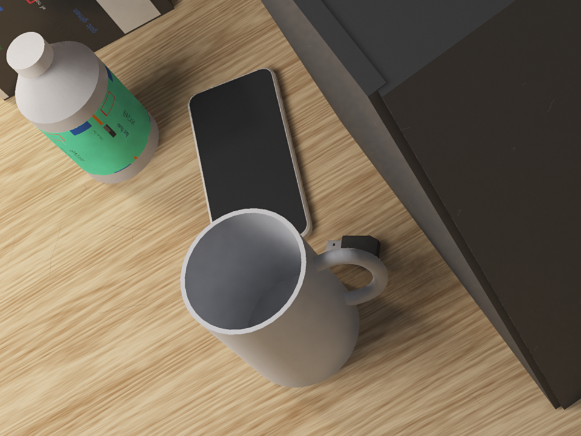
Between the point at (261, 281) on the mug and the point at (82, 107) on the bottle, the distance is 178 mm.
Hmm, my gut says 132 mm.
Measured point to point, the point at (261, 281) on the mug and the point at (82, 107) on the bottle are 178 mm apart.
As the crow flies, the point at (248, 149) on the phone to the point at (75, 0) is 188 mm.
